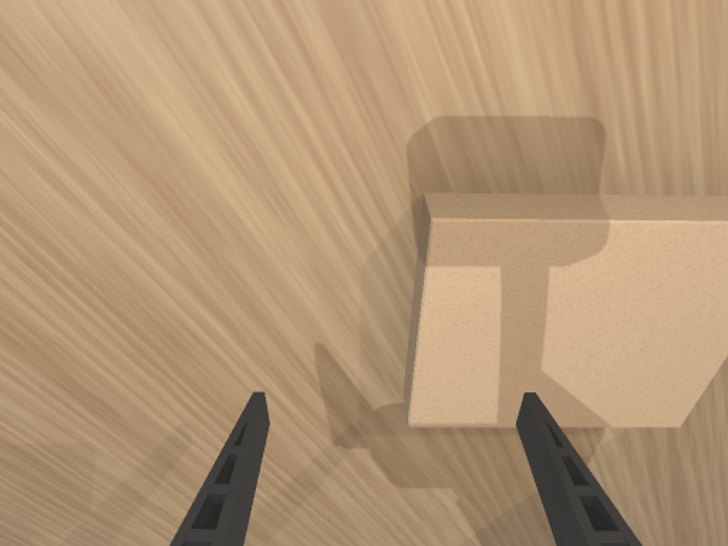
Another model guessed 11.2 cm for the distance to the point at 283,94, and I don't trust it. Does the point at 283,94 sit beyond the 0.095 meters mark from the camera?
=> Yes.
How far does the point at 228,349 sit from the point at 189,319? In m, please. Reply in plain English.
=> About 0.024 meters.
